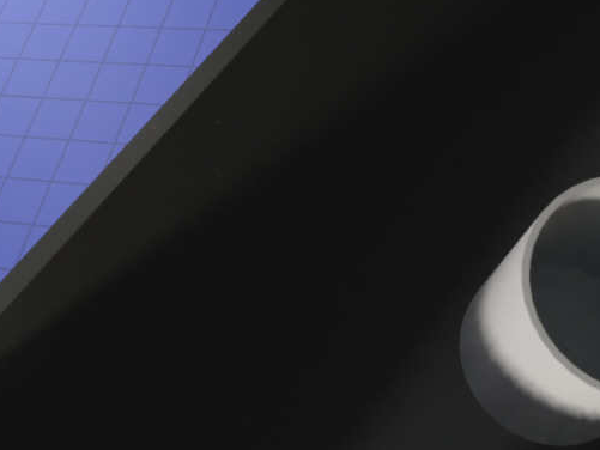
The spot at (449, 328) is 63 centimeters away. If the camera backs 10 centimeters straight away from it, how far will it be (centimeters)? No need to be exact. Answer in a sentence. Going by the figure you gave, it's 73 centimeters.
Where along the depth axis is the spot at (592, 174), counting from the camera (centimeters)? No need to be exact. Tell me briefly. 67 centimeters.
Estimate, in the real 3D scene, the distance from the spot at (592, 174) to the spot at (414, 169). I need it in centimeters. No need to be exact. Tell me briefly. Straight line: 11 centimeters.
